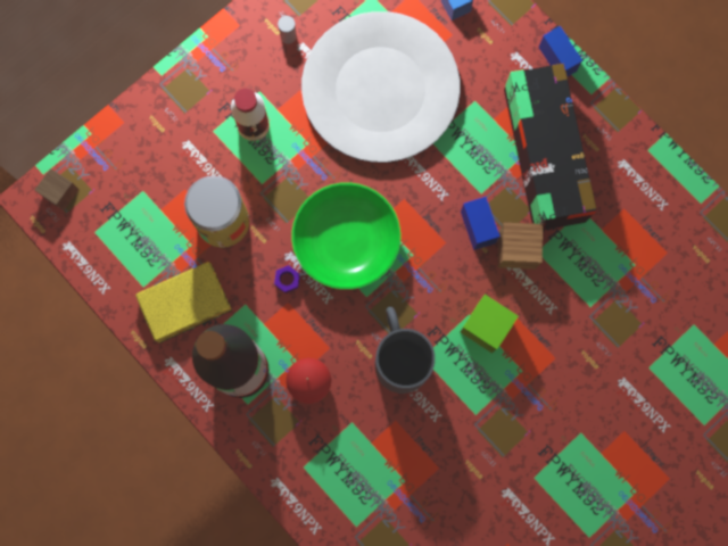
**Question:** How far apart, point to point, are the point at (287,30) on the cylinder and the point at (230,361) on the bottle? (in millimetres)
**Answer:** 524

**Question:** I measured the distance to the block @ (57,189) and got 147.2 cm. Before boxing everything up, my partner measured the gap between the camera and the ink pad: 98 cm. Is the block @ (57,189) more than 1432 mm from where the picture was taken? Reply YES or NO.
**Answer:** YES.

